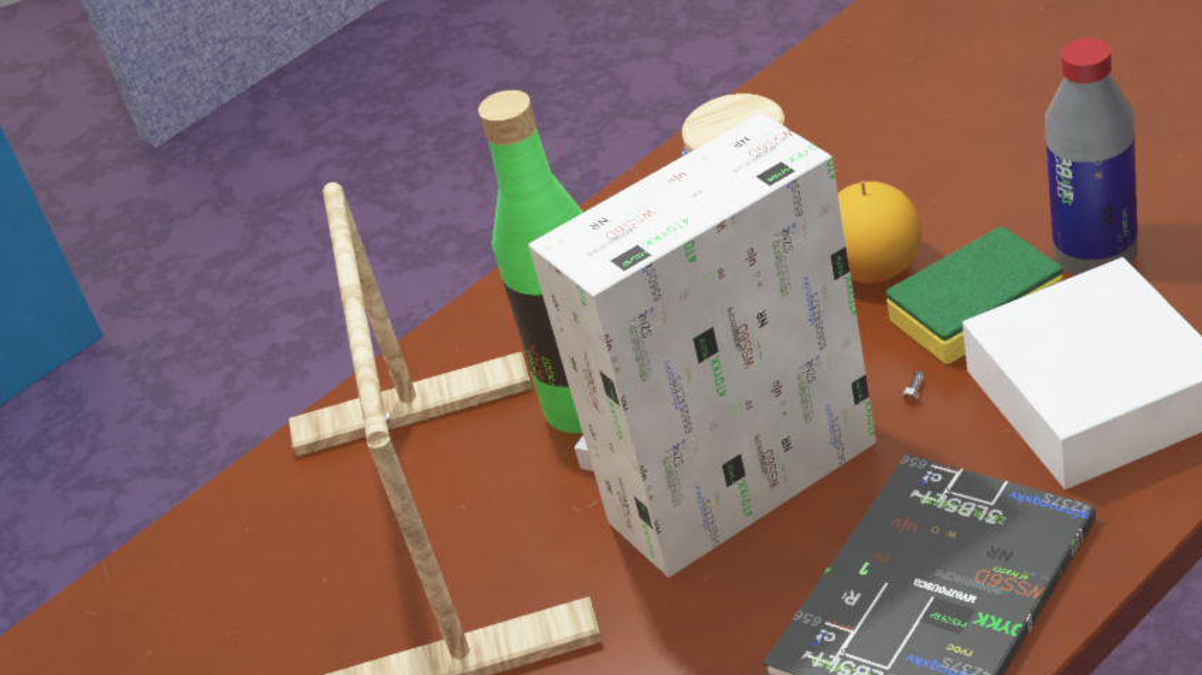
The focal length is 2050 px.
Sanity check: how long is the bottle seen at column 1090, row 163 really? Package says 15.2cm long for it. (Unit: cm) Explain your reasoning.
Actual size = 15.2 cm (your figure)
No estimate is needed, so the answer is 15.2 cm.
